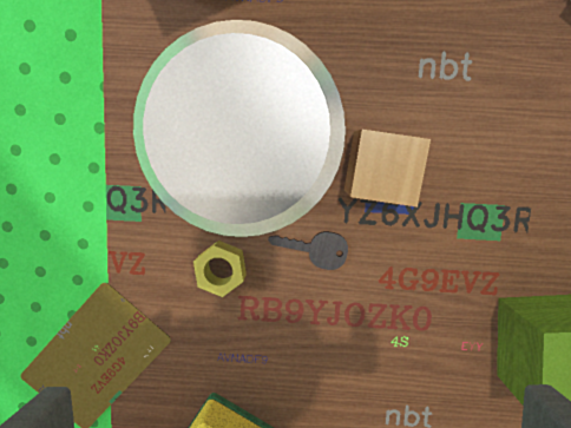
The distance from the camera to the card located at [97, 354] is 26 centimeters.
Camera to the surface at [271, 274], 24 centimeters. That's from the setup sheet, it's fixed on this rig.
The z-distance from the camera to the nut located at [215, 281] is 23 centimeters.
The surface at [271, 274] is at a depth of 24 centimeters.
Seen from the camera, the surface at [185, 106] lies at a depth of 10 centimeters.
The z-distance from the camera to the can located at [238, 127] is 10 centimeters.
